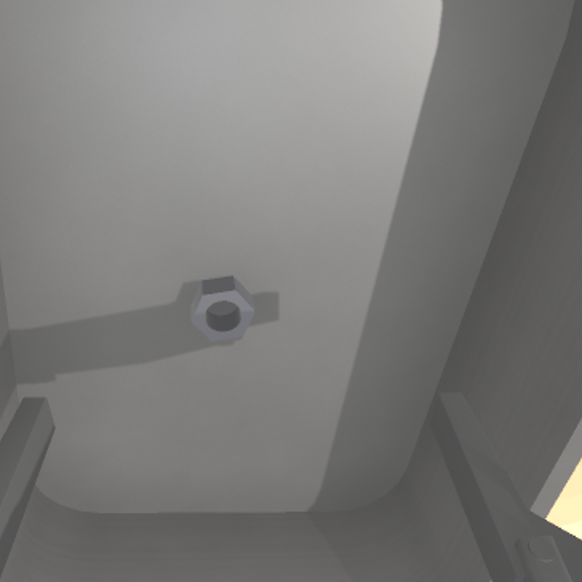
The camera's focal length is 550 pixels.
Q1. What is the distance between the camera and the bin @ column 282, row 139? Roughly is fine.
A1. 17 centimeters

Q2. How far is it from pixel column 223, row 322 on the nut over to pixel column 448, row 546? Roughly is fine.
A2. 12 centimeters

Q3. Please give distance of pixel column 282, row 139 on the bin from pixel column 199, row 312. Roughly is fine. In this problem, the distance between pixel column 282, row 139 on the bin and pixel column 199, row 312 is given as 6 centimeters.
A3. 6 centimeters

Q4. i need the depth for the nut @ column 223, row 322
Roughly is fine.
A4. 19 centimeters

